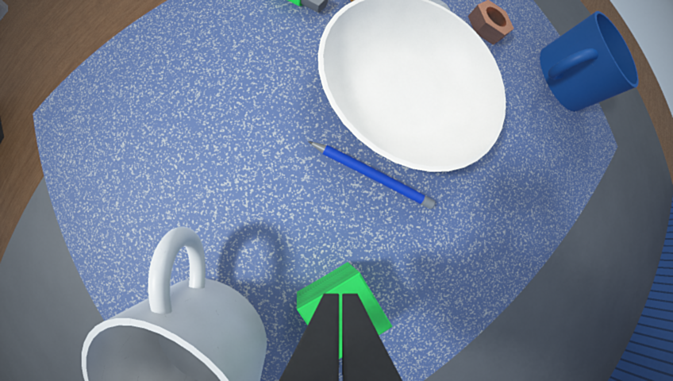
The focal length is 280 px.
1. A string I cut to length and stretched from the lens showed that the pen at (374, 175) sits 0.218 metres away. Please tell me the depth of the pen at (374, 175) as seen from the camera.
0.218 metres
